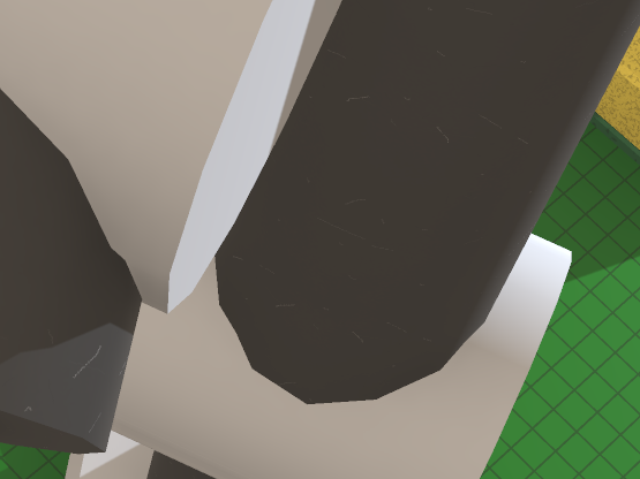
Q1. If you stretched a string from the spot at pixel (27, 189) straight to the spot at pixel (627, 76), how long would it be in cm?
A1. 49.7 centimeters.

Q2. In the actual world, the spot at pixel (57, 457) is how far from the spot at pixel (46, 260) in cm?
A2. 42.7 centimeters.

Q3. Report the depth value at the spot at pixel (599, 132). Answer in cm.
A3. 76.5 centimeters.

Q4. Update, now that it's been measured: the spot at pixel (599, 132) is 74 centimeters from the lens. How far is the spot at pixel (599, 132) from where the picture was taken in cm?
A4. 74 centimeters.

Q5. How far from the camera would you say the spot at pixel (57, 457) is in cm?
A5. 65.7 centimeters.

